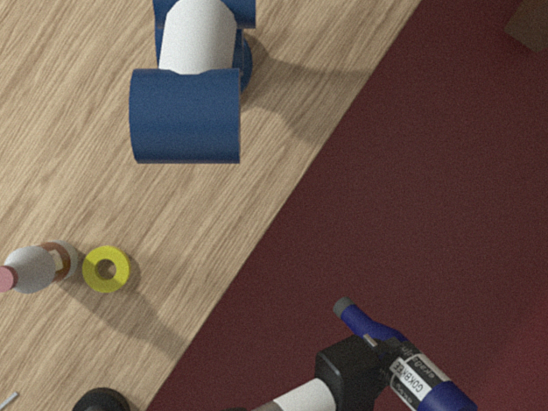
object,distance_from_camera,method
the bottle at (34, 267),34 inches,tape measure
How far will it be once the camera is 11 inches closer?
That would be 23 inches.
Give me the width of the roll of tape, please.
2.8 inches wide.
